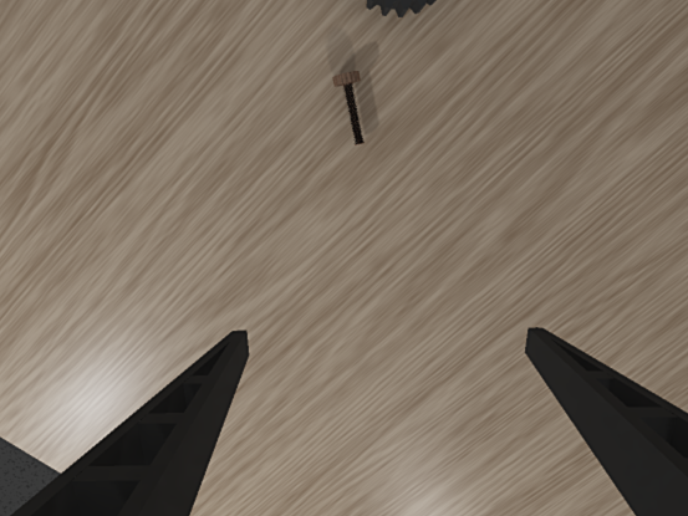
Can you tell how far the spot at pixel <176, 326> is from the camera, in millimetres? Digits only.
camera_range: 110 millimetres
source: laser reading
110
